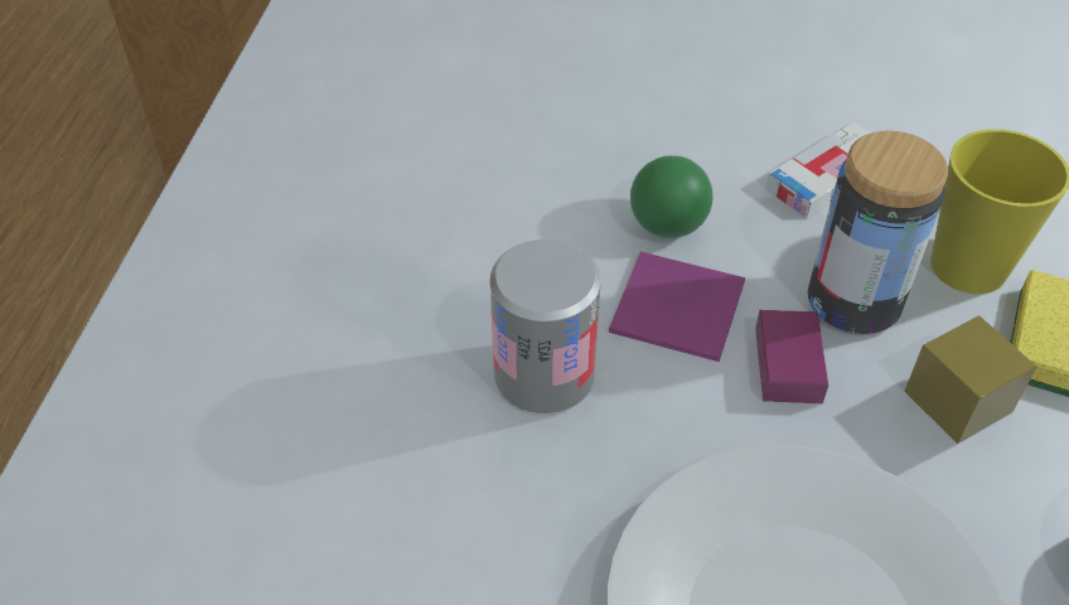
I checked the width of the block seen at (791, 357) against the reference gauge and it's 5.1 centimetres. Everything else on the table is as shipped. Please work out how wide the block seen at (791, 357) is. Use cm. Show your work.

True size: about 5.1 cm (your figure)
So the width is 5.1 cm.
